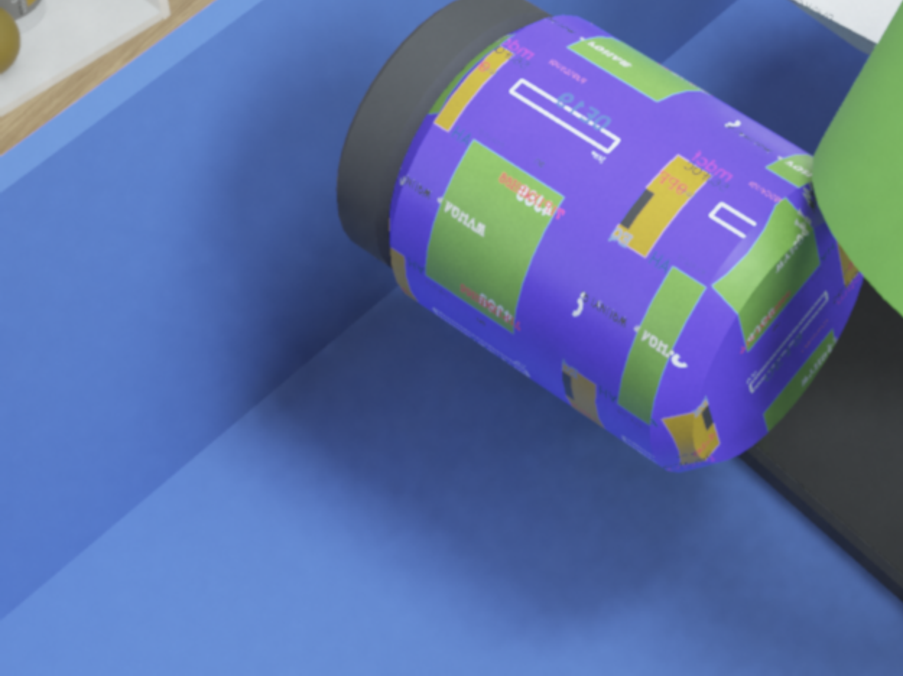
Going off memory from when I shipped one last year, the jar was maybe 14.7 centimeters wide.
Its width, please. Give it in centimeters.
6.8 cm

